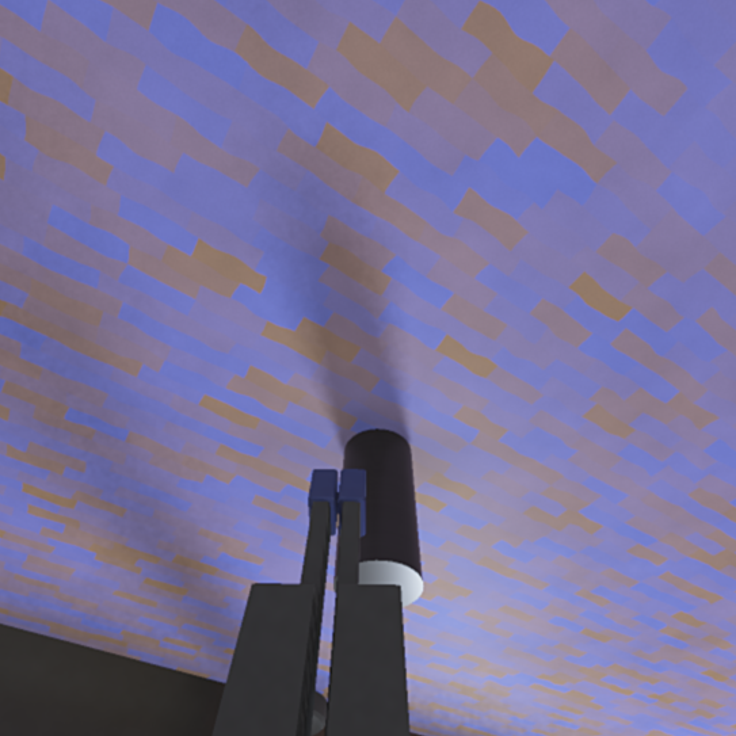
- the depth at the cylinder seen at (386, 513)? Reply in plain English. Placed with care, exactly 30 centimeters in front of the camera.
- That's 30 centimeters.
